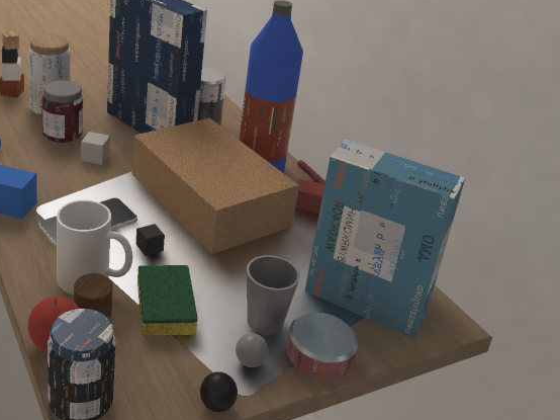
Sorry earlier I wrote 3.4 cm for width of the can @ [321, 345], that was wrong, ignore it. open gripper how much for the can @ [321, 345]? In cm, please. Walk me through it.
Depth ≈ 89.1 cm
Edges: (288, 337), (355, 354)
Apparent size = √((355 − 288)² + (354 − 337)²) = 69 px
Focal length ≈ 730 px
Physical size = depth × apparent size ÷ focal length = 89.1 × 69 ÷ 730 = 8.4 cm
